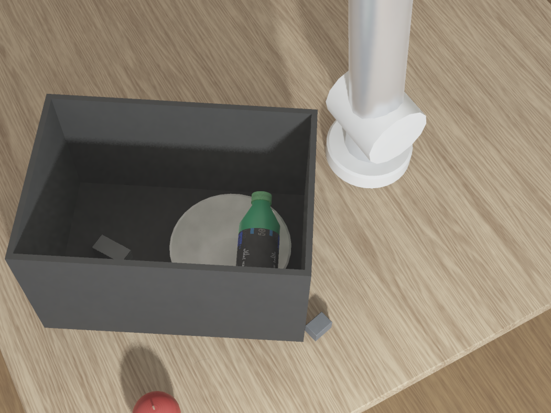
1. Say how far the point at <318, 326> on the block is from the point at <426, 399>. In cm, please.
72.1 centimetres
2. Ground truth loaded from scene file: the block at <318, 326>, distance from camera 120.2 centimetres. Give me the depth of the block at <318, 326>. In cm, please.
120.2 centimetres
